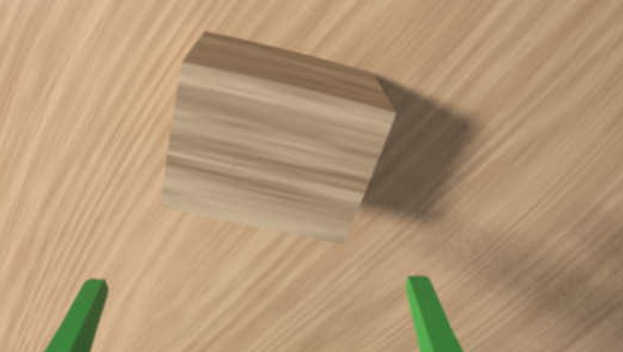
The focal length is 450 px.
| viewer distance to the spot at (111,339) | 0.26 meters |
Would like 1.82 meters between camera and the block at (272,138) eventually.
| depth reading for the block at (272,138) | 0.15 meters |
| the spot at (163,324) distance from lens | 0.25 meters |
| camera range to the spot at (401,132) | 0.2 meters |
